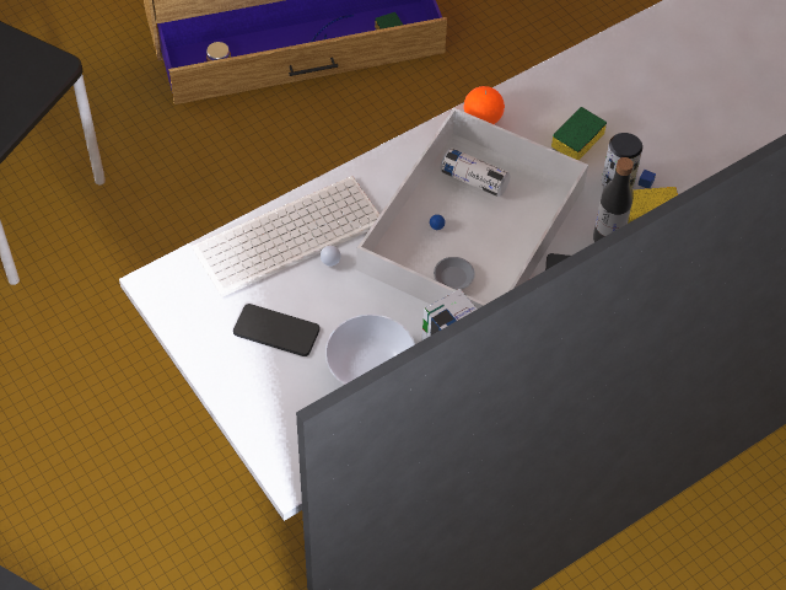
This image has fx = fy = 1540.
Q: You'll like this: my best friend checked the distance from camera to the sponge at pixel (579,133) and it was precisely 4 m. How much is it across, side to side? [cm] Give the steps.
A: Depth = 400.0 cm (given)
Opposite edges: (566, 121), (591, 146)
Span in pixels = √((591 - 566)² + (146 - 121)²) = 35 px
True span = depth · span in pixels / focal length = 400.0 · 35 / 1540 = 9.1 cm
